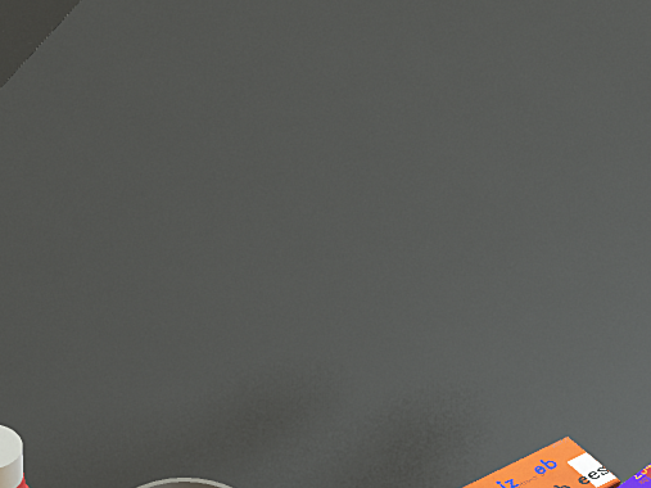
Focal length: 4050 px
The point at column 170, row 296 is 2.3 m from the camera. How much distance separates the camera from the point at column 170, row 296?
2.3 m

